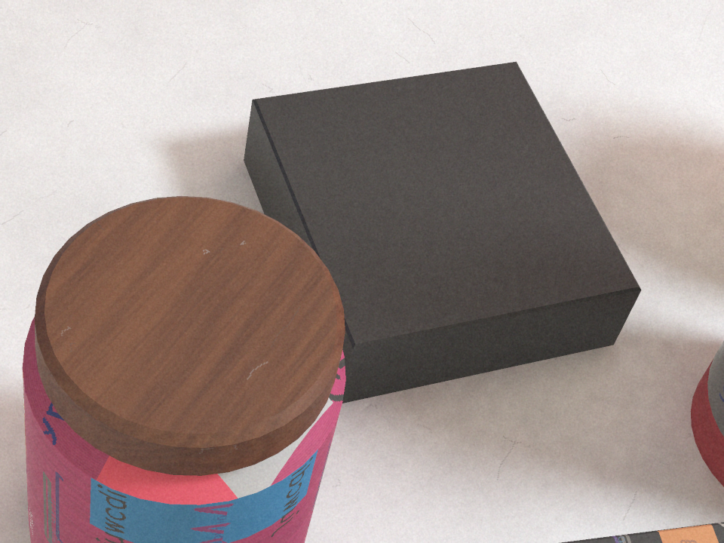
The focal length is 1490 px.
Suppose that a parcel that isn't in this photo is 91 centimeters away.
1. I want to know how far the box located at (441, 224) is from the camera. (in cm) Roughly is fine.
43
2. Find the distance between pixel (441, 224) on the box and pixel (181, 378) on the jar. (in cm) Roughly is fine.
14
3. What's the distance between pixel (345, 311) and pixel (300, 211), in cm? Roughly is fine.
4
